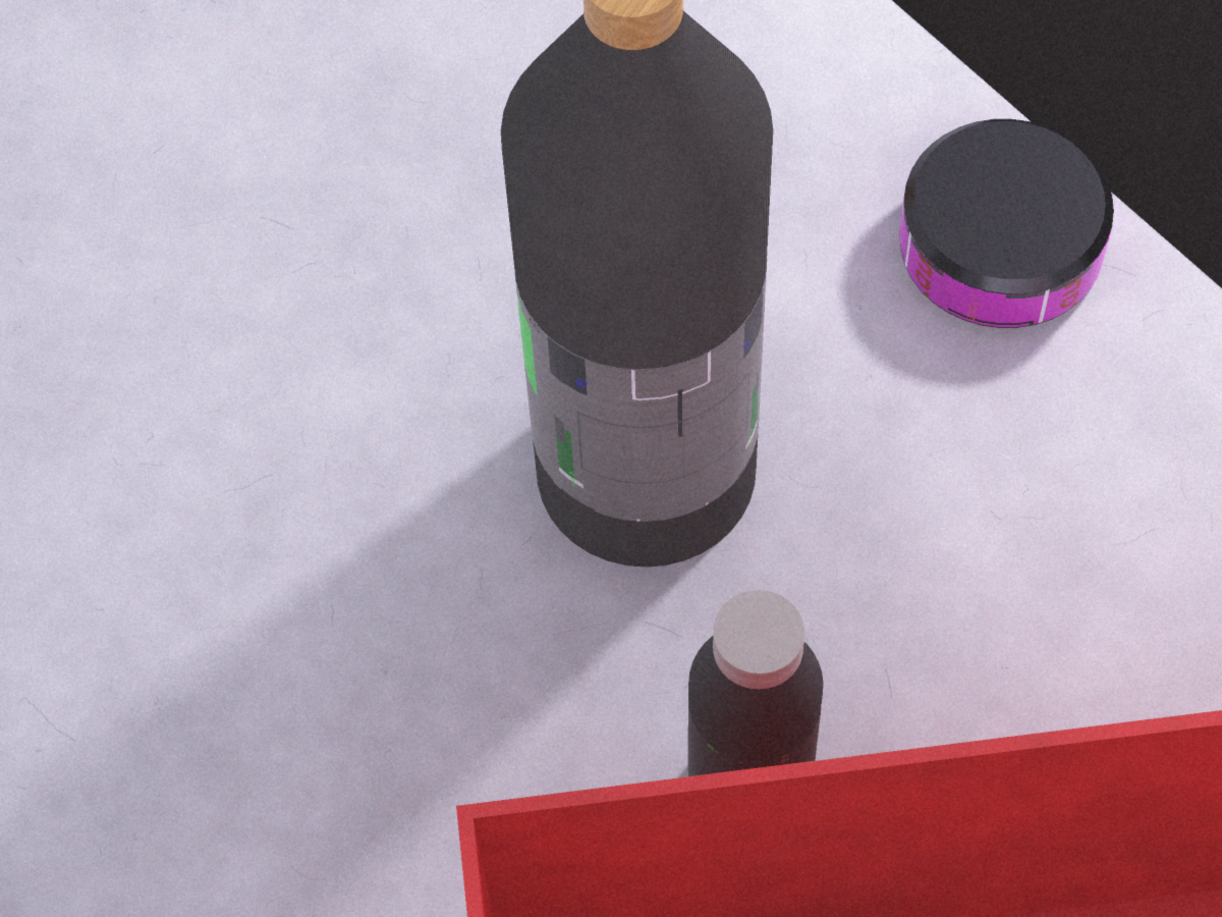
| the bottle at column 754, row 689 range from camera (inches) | 34.5 |
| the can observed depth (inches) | 41.9 |
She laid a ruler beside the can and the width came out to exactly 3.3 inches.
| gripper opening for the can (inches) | 3.3 |
